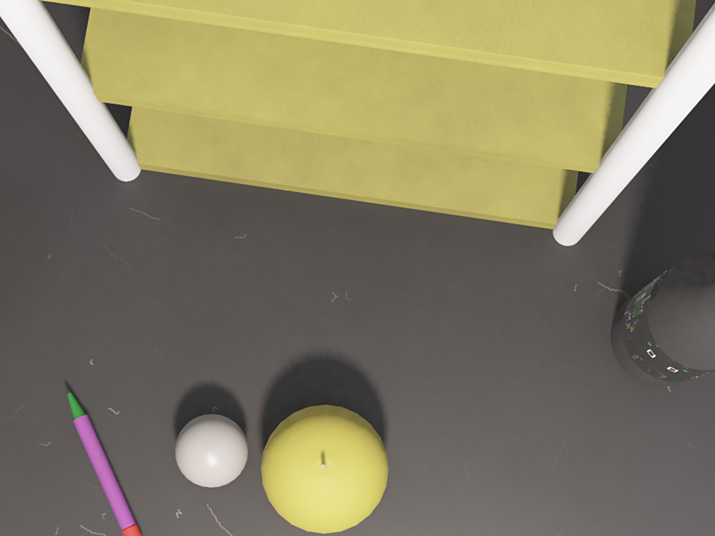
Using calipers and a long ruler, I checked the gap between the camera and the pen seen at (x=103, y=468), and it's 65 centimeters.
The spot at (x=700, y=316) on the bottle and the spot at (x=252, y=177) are 22 centimeters apart.
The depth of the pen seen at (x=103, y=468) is 65 centimeters.
